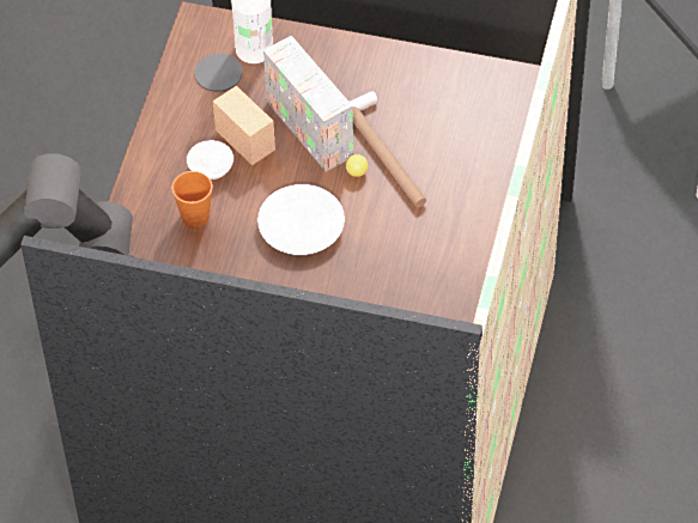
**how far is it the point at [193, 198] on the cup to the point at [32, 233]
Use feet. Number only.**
1.4

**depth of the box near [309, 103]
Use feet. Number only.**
16.2

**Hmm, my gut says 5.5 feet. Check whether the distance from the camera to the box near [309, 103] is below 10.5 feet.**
no

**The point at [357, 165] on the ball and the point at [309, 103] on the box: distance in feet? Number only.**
0.5

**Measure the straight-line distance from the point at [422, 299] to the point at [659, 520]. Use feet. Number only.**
2.9

